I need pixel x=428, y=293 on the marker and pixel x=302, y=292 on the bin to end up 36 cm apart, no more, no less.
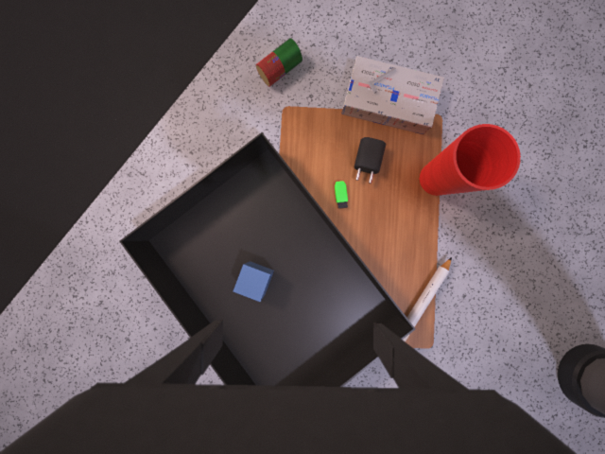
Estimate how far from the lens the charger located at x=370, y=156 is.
~33.5 cm
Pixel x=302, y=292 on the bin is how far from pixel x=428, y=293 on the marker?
~17.8 cm
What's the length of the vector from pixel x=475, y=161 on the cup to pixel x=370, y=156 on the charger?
~13.2 cm
